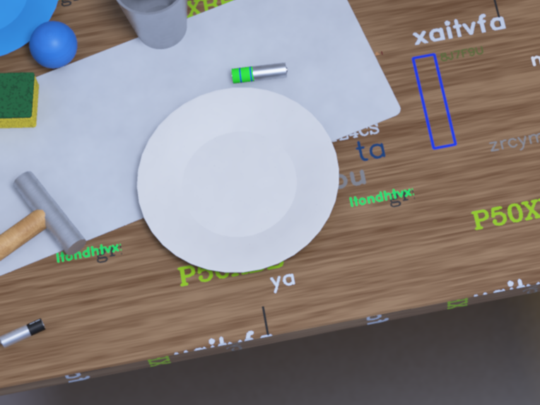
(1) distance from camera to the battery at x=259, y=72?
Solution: about 2.15 meters
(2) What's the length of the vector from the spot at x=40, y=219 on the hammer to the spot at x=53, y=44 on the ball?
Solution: about 0.21 meters
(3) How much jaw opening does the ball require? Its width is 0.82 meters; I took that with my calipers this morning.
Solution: About 0.06 meters, going by the photo. Is 0.82 meters a typo?
